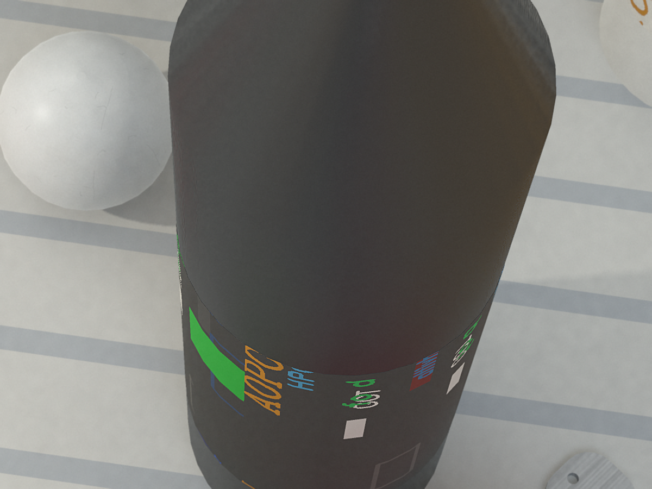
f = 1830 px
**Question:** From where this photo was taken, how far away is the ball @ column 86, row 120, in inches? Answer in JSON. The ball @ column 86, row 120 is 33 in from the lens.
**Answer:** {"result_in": 33}

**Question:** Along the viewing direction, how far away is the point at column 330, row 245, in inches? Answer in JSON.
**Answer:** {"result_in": 21.7}

